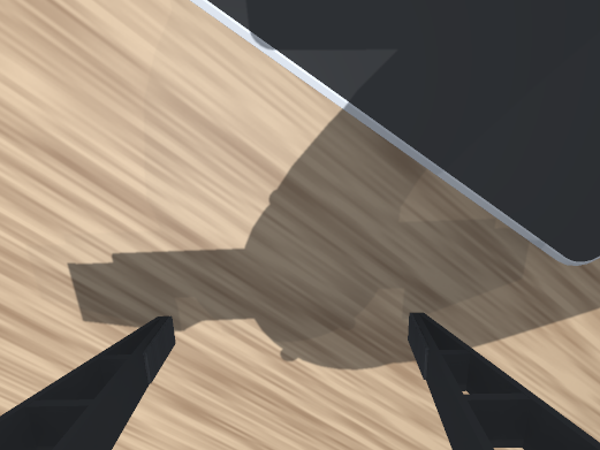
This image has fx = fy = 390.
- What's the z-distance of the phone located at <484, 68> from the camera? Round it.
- About 9 centimeters
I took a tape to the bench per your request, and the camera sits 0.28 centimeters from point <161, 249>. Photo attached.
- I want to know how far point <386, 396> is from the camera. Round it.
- About 13 centimeters
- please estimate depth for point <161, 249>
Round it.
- It looks closer to 11 centimeters, so I'd double-check that 0.28 centimeters.
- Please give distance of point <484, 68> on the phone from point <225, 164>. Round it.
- About 7 centimeters
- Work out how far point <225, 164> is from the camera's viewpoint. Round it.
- About 10 centimeters
